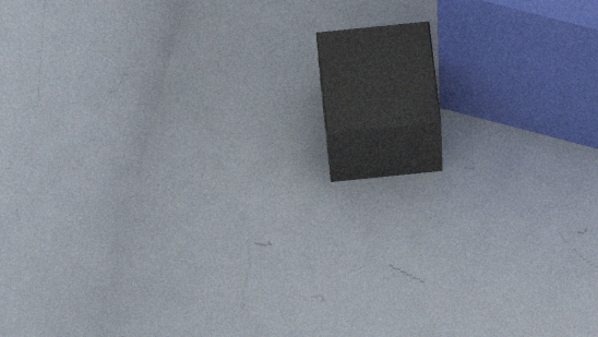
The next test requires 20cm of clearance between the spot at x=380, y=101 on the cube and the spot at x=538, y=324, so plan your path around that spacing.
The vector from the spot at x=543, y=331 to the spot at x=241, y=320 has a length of 5.4cm.
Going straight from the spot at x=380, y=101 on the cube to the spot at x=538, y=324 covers 4.9cm.
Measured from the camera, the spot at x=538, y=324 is 72.2cm away.
